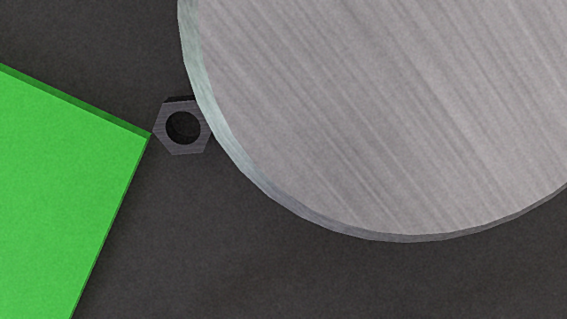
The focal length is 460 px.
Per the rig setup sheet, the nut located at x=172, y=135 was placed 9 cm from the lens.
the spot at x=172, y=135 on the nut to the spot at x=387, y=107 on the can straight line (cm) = 5
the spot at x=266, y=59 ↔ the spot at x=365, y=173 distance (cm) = 2
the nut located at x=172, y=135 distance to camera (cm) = 9
